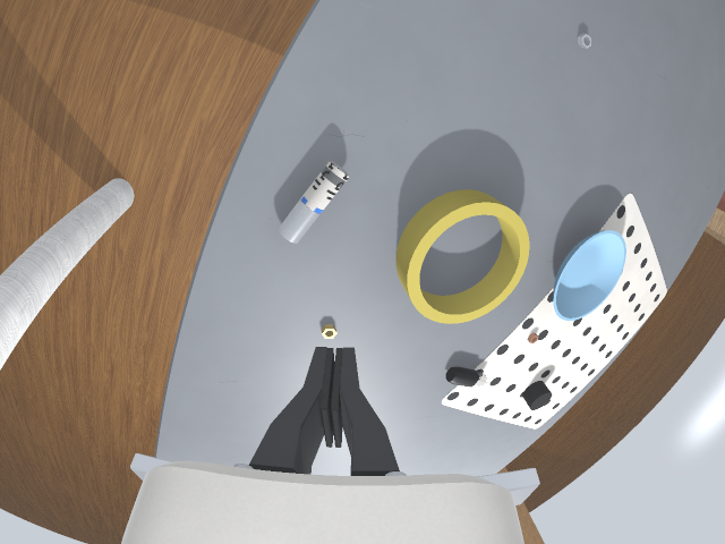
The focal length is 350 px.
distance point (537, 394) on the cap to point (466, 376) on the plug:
0.129 m
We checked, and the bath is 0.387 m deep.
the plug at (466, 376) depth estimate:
0.298 m
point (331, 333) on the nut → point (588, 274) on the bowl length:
0.244 m
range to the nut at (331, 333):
0.251 m
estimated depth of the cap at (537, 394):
0.35 m
